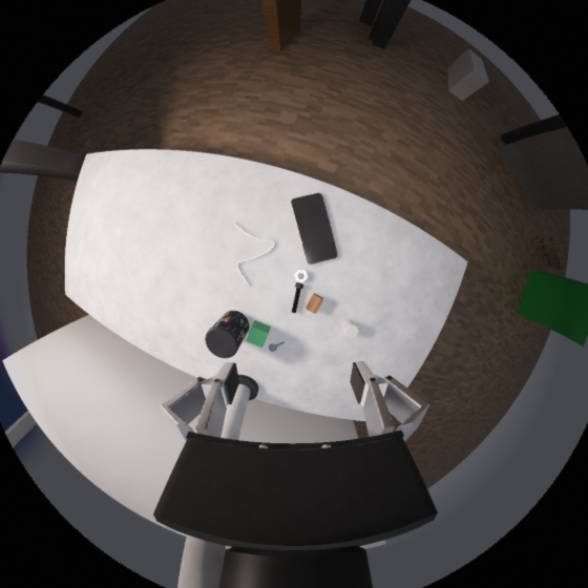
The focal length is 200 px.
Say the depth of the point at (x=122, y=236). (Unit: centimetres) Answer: 42.3 cm
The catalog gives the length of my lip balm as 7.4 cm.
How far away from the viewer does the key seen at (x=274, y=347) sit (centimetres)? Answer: 49 cm
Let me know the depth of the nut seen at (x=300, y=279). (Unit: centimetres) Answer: 43.9 cm
